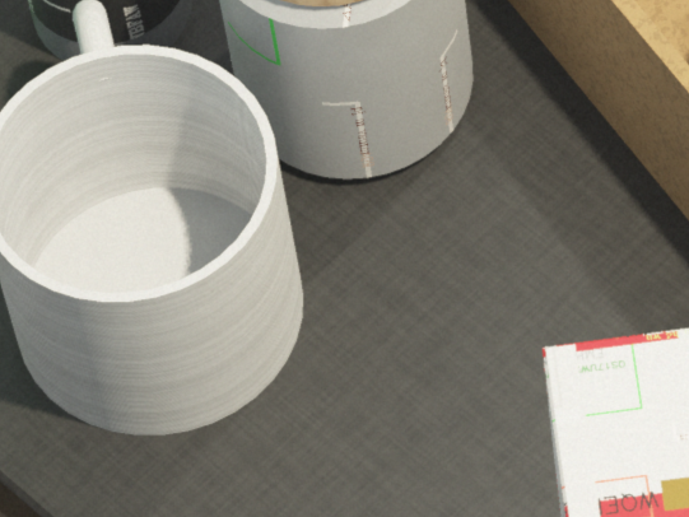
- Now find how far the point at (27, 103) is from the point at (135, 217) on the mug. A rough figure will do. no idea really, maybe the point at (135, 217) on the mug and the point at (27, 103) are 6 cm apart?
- roughly 7 cm
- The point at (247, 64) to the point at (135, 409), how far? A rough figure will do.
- Straight line: 11 cm.
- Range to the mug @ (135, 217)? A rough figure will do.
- The mug @ (135, 217) sits about 148 cm away.
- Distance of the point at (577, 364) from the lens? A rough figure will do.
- About 120 cm from the camera.
